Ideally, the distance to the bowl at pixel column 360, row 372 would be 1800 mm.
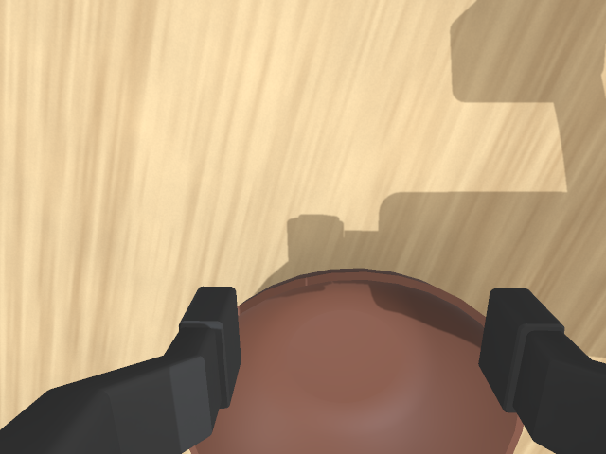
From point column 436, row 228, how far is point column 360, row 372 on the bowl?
About 80 mm
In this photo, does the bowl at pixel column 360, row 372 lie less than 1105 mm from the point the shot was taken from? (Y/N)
Y
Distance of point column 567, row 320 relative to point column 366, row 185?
About 116 mm
